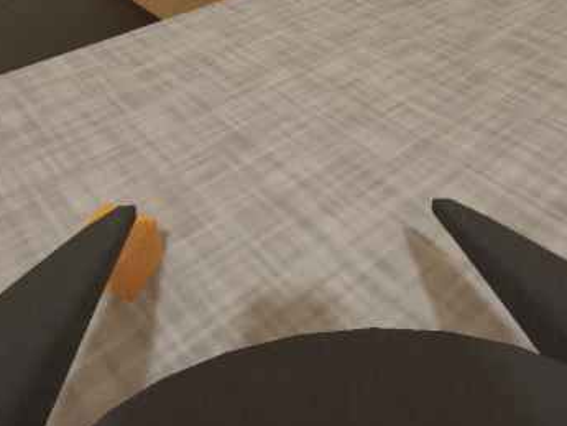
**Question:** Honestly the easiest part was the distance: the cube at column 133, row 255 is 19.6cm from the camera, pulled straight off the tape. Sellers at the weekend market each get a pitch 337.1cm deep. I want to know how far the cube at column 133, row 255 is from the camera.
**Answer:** 19.6cm.

